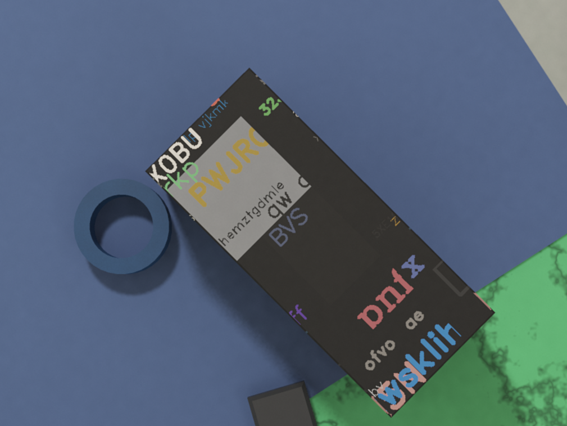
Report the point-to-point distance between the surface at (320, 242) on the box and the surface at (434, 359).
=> 7.3cm
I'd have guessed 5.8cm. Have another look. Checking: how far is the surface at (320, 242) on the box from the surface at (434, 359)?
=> 7.3cm
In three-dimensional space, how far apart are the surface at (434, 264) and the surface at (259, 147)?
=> 9.4cm
